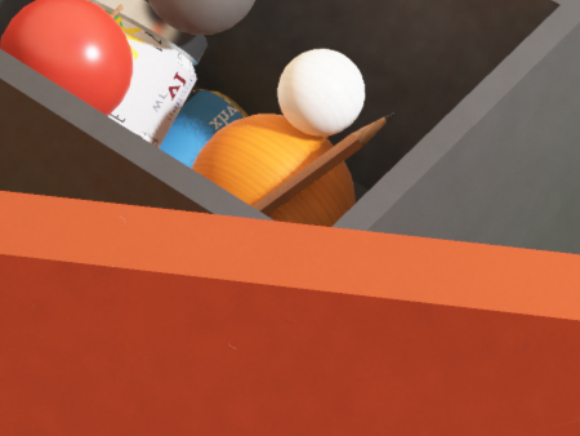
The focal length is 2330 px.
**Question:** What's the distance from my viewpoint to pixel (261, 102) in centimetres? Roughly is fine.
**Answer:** Roughly 129cm.

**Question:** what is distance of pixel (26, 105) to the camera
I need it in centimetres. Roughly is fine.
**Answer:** Roughly 104cm.

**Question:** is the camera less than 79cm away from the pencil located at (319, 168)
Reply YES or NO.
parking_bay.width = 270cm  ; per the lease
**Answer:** NO.

